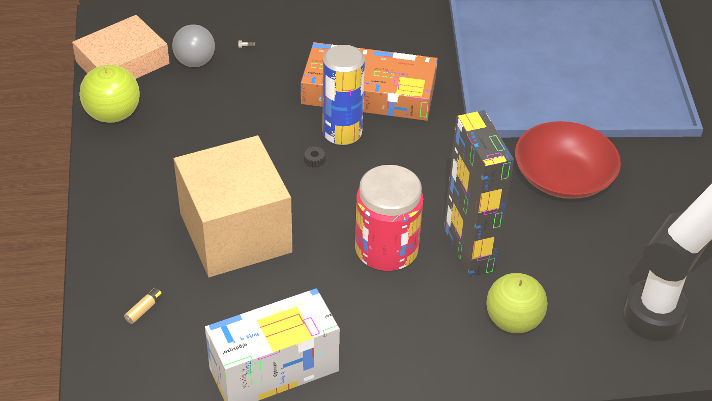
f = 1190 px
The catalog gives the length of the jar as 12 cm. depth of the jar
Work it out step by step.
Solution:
Actual size = 12.0 cm, as given
Opposite edges: (386, 270), (391, 165)
Size in the image = sqrt((391 - 386)^2 + (270 - 165)^2) = 105 px
Depth = focal length * actual size / size in the image = 1190 * 12.0 / 105 = 136.0 cm
